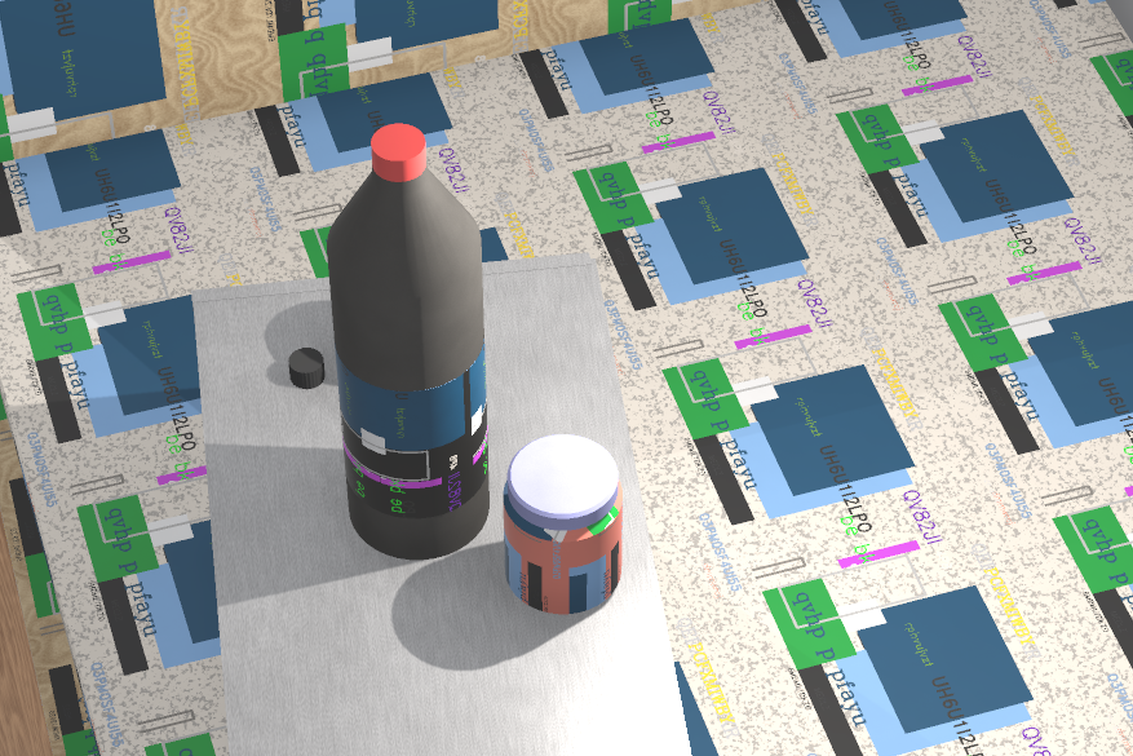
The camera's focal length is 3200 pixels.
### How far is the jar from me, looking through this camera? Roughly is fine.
1.9 meters.

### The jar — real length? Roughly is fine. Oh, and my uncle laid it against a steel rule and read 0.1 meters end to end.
0.1 meters.

